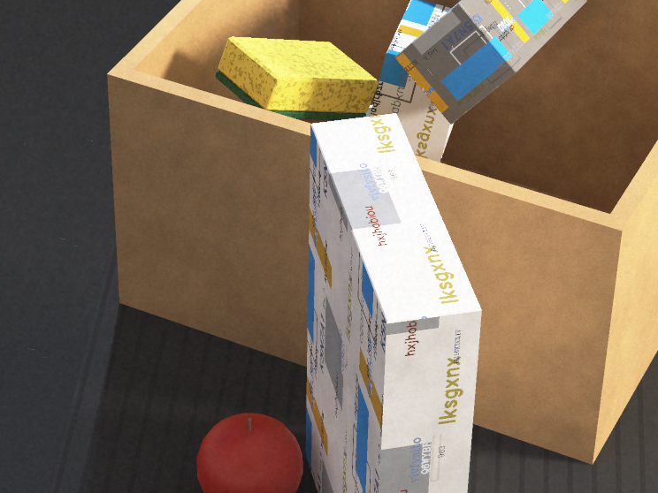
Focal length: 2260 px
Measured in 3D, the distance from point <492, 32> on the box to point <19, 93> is 1.6 m.
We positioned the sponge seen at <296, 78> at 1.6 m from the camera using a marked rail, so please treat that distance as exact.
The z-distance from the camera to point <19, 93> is 3 m.
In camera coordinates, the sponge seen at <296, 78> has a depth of 1.6 m.
